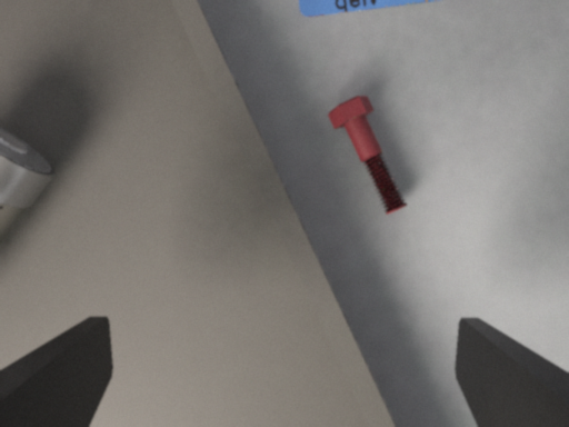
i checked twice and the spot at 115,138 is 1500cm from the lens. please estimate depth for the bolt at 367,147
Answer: 16.7cm
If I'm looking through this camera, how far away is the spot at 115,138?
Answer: It looks closer to 17.9cm, so I'd double-check that 1500cm.
